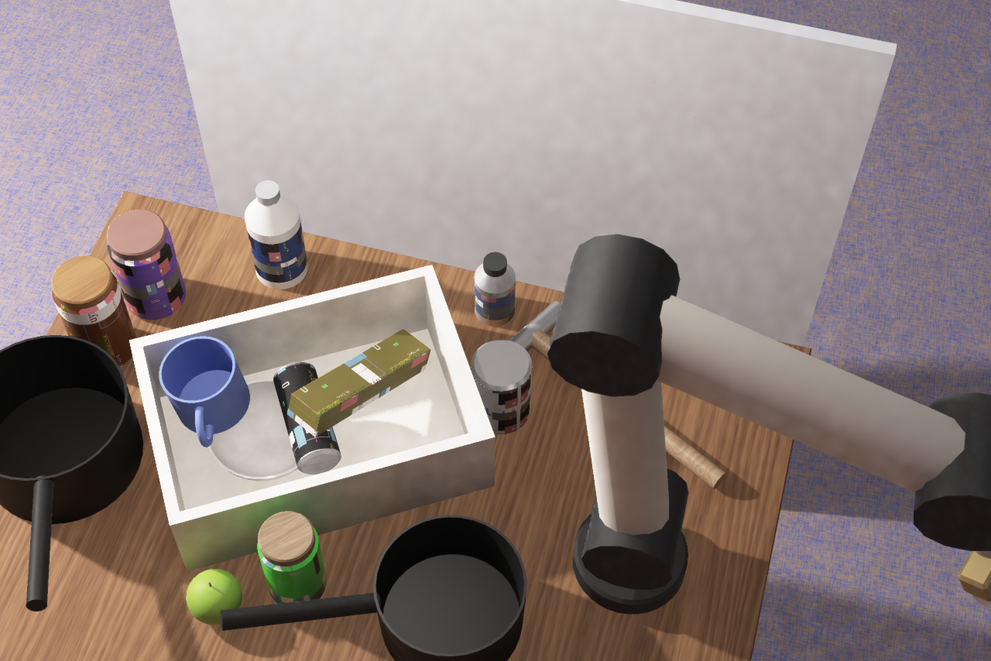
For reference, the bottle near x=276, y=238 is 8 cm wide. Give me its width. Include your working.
Real size ≈ 8.0 cm (from the question)
So the width is 8.0 cm.
